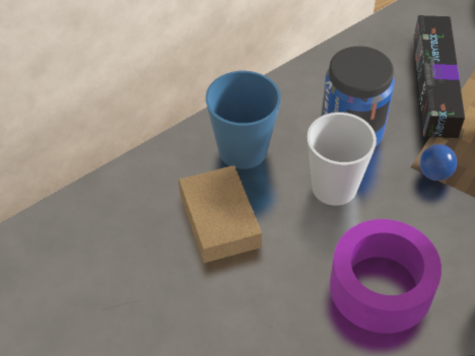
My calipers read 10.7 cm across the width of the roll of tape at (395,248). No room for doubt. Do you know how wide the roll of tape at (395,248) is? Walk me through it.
Actual size ≈ 10.7 cm (given)
So the width is 10.7 cm.
